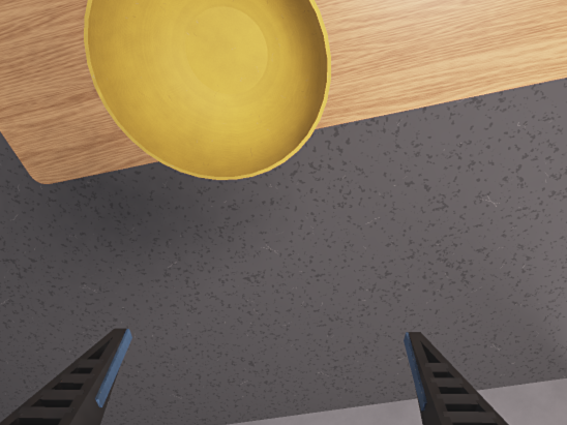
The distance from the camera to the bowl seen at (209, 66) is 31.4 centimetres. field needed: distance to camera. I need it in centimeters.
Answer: 31.4 centimetres.
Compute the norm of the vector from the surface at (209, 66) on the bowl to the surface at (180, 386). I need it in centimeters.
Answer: 44.7 centimetres.
